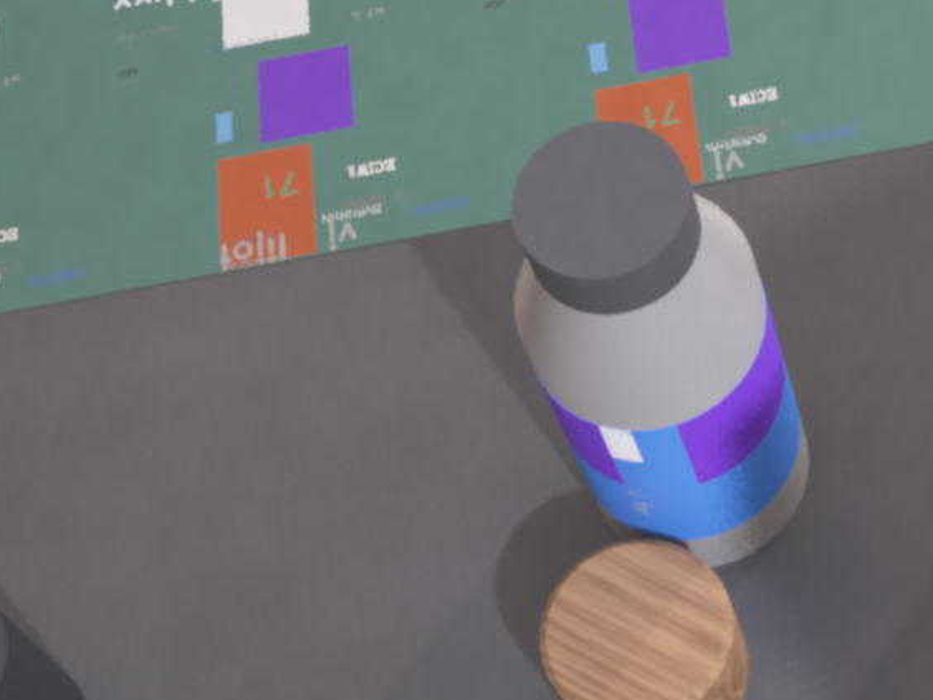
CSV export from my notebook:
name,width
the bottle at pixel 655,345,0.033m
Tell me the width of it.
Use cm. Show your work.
True span = 3.3 cm (your figure)
There's nothing to calculate: the width is 3.3 cm.
